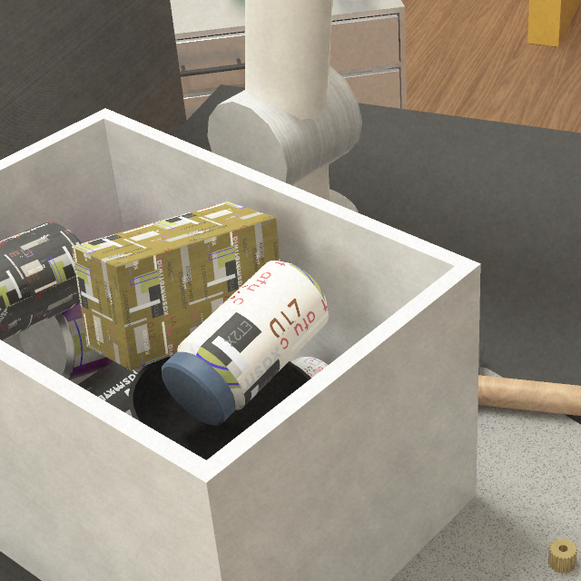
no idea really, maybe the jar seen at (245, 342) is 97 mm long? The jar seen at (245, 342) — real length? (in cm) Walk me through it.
Depth ≈ 85.4 cm
Opposite edges: (182, 405), (309, 277)
Span in pixels = √((309 - 182)² + (405 - 277)²) = 180 px
Focal length ≈ 1260 px
Physical span = depth × span in pixels / focal length = 85.4 × 180 / 1260 = 12.2 cm
